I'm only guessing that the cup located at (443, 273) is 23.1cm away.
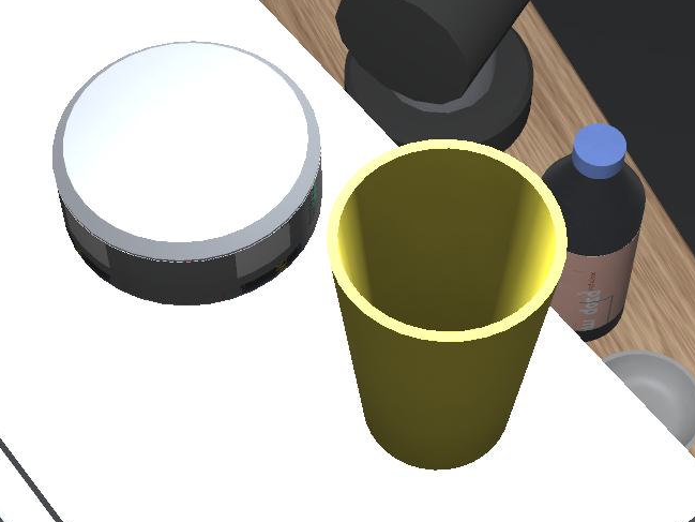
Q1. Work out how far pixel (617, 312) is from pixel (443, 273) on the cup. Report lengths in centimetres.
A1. Just about 68.5 cm.

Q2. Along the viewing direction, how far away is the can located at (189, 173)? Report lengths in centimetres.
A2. It's about 63.5 cm away.

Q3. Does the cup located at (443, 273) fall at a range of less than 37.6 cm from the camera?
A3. no

